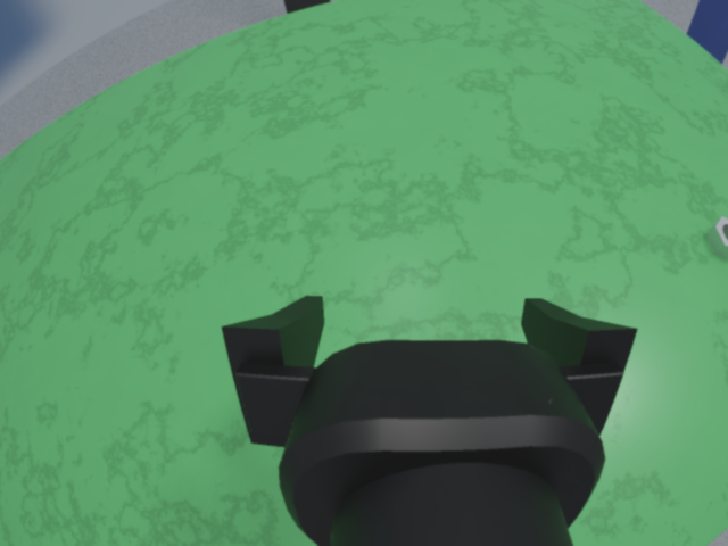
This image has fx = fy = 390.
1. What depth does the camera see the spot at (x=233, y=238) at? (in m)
0.31
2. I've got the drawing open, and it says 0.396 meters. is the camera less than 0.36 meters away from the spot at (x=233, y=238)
no
